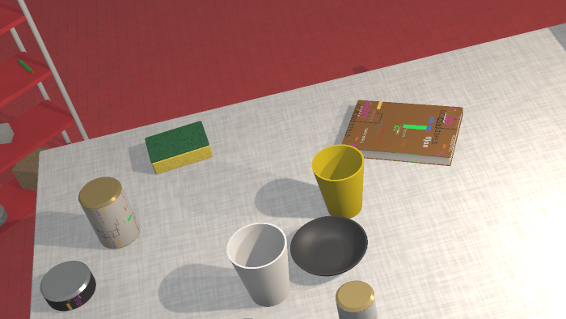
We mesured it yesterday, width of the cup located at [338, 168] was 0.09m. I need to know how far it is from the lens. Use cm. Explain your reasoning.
Actual size = 9.0 cm (given)
Endpoints: (316, 180), (362, 182)
Size in the image = sqrt((362 - 316)**2 + (182 - 180)**2) = 46 px
Focal length ~ 770 px
Depth = focal length * actual size / size in the image = 770 * 9.0 / 46 = 150.7 cm
